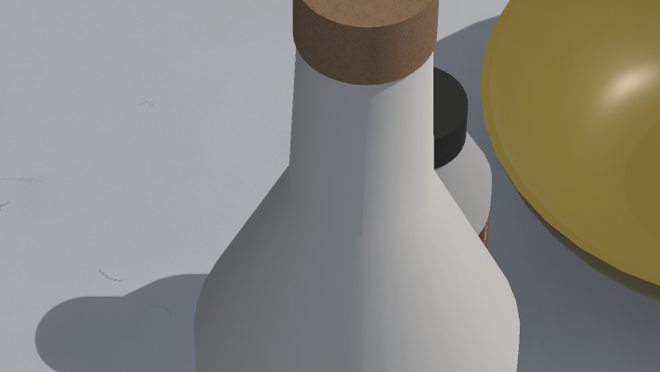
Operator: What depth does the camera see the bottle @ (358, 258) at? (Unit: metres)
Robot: about 0.624 metres
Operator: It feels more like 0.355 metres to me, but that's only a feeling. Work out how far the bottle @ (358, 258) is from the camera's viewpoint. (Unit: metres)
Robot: about 0.624 metres
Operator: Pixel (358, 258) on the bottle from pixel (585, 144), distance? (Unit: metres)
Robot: about 0.333 metres
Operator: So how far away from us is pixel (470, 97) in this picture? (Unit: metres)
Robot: about 0.97 metres
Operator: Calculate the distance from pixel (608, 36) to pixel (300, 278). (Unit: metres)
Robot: about 0.352 metres
